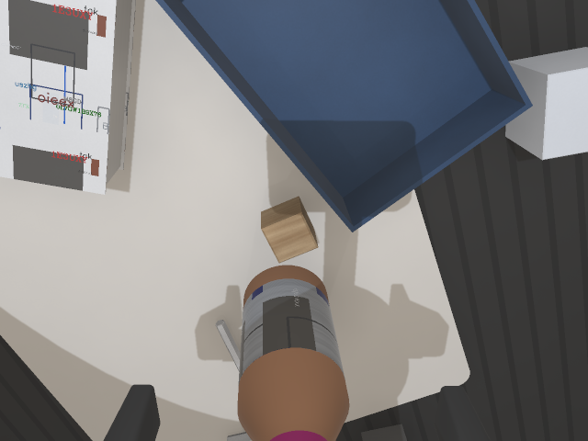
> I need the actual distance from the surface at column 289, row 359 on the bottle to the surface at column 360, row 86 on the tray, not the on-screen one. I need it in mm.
Around 136 millimeters
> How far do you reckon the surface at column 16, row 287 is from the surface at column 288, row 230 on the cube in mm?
Around 167 millimeters
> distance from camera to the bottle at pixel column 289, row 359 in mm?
Around 217 millimeters
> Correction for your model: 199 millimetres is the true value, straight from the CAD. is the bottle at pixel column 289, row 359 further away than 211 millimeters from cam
No
